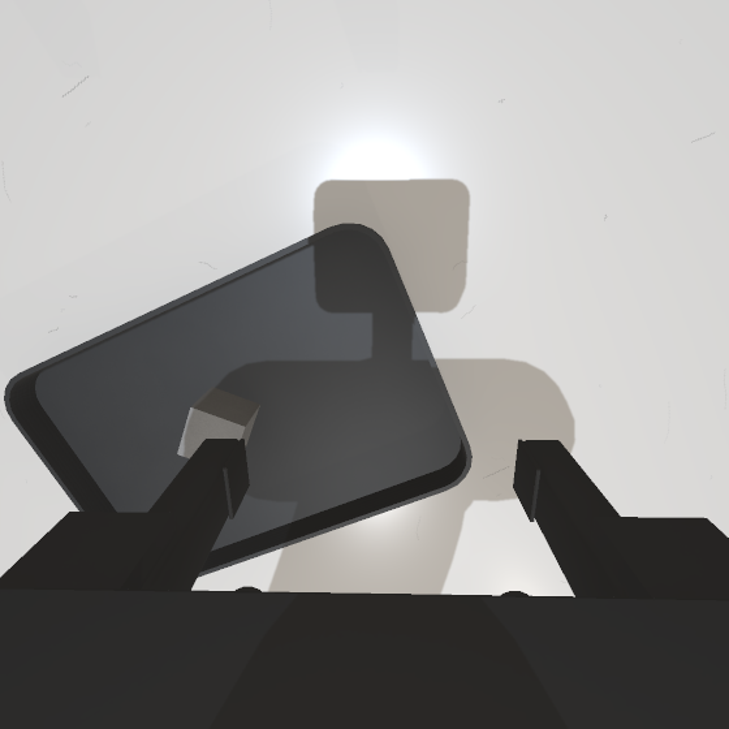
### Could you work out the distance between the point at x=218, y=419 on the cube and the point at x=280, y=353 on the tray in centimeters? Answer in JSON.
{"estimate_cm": 3.8}

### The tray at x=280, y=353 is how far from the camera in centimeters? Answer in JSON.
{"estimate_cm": 18.9}

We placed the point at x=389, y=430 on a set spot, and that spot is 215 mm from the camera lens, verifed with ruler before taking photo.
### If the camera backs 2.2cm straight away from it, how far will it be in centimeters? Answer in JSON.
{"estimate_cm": 23.7}

